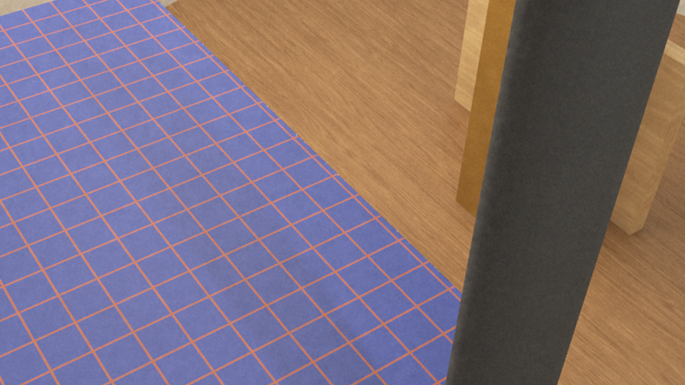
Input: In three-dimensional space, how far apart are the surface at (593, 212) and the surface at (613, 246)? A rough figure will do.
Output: Just about 76 inches.
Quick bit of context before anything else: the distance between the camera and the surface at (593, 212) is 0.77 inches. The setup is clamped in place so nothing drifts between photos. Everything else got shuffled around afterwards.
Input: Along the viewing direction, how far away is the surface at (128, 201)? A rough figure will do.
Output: Around 39 inches.
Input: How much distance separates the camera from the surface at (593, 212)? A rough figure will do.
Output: About 17 inches, going by the photo. Is 0.77 inches a typo?
